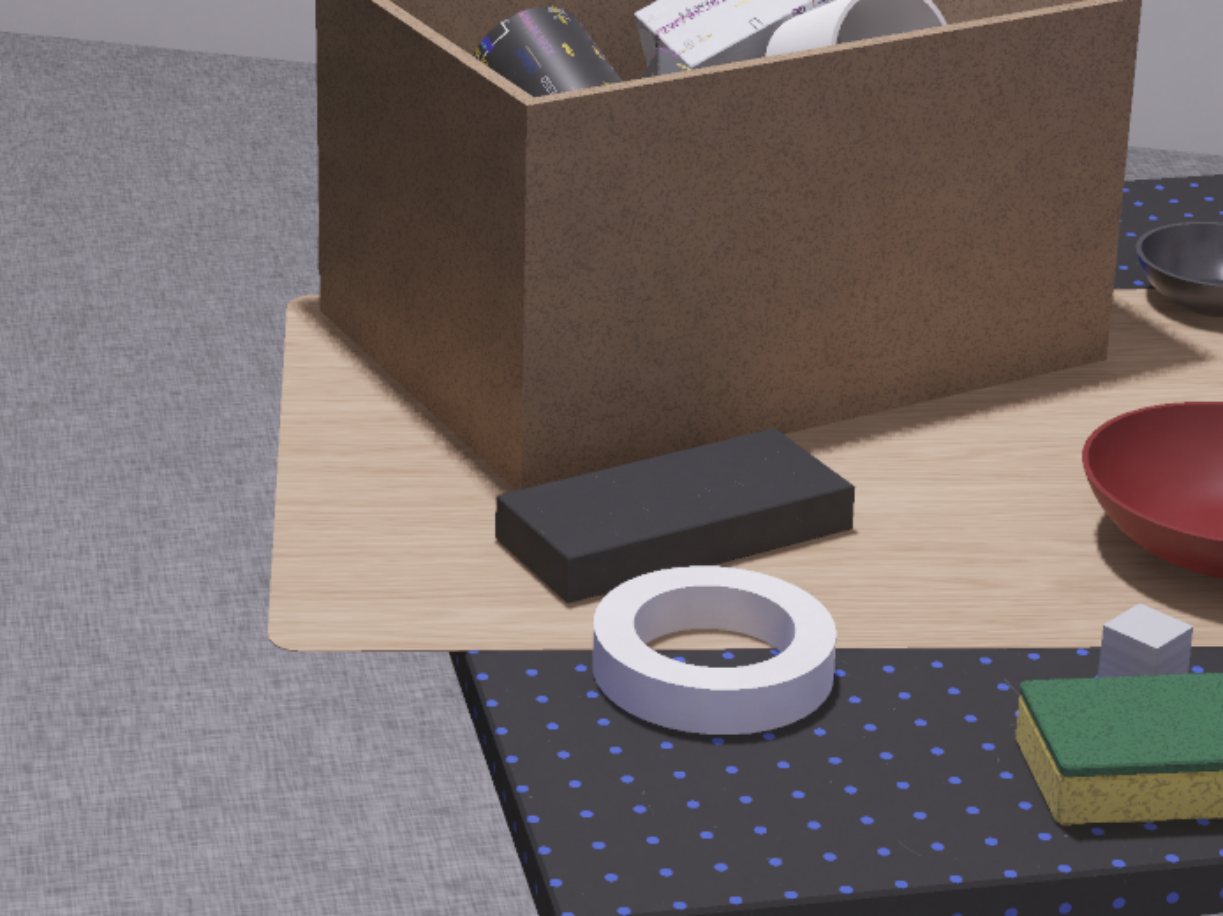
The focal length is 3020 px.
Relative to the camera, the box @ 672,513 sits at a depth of 152 centimeters.
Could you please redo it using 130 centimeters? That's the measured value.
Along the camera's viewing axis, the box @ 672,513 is 130 centimeters out.
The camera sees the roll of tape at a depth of 117 centimeters.
